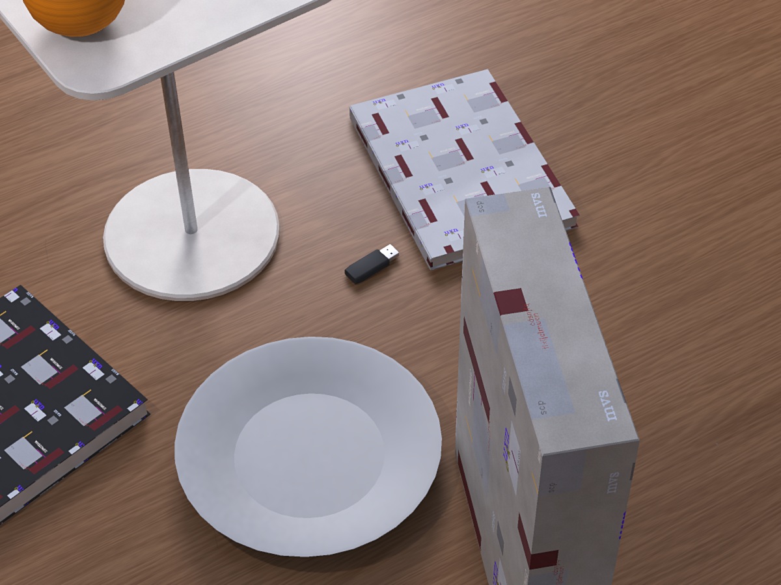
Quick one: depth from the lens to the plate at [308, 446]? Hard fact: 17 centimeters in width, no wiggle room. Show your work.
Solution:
True size = 17.0 cm (your figure)
Edge pixels: (175, 458), (440, 434)
Size in pixels = √((440 - 175)² + (458 - 434)²) = 266 px
Focal length ≈ 1570 px
Depth = focal length × true size / size in pixels = 1570 × 17.0 / 266 = 100.3 cm
